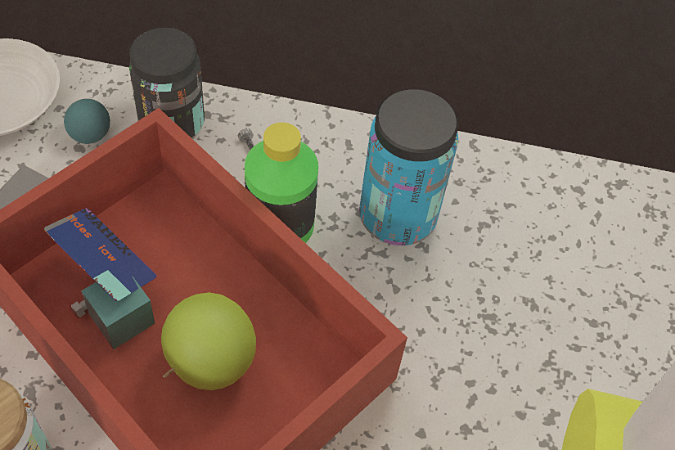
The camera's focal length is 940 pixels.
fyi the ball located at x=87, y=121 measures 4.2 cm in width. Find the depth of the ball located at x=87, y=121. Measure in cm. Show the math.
Real size ≈ 4.2 cm (given)
Opposite edges: (64, 121), (110, 121)
Size in pixels = 110 - 64 = 46 px
Depth = focal length × real size / size in pixels = 940 × 4.2 / 46 = 85.8 cm
